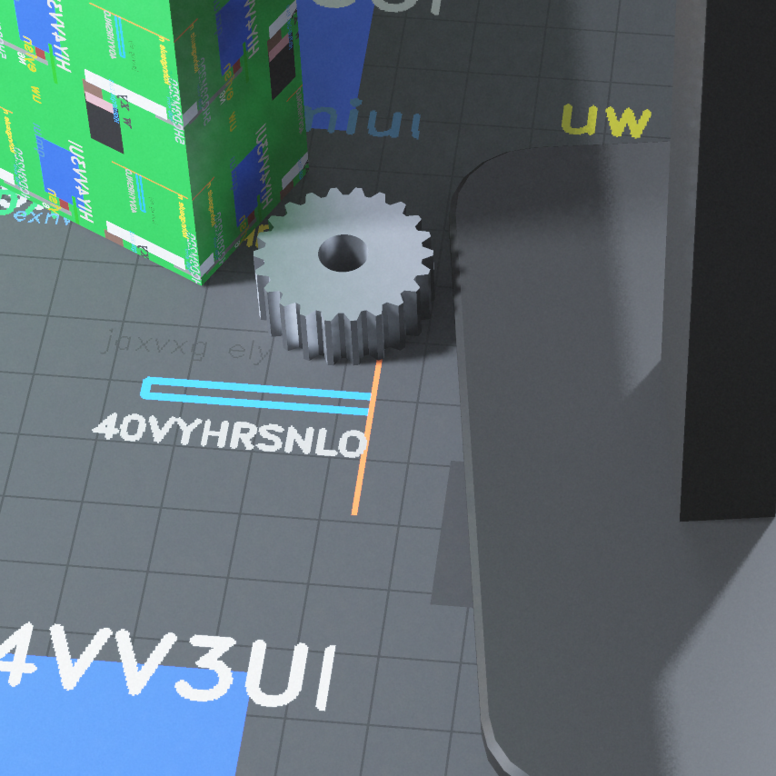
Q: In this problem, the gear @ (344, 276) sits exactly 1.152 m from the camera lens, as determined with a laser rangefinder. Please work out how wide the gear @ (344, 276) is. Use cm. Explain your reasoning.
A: Depth = 115.2 cm (your figure)
Opposite edges: (255, 279), (433, 273)
Size in pixels = sqrt((433 - 255)^2 + (279 - 273)^2) = 178 px
Focal length: about 3420 px
Real size = depth * size in pixels / focal length = 115.2 * 178 / 3420 = 6.0 cm
